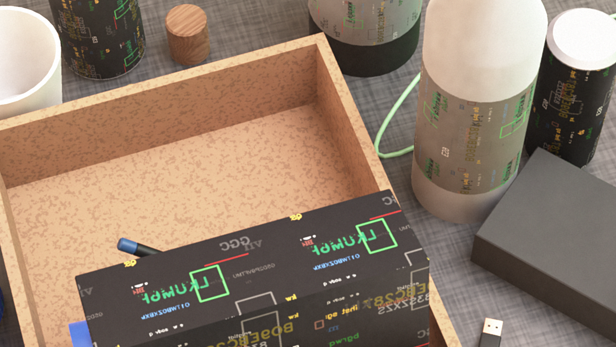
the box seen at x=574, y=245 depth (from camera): 92.8 centimetres
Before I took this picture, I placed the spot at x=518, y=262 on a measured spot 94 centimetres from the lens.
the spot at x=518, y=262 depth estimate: 94 centimetres
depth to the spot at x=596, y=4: 110.9 centimetres
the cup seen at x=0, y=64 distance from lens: 103.7 centimetres
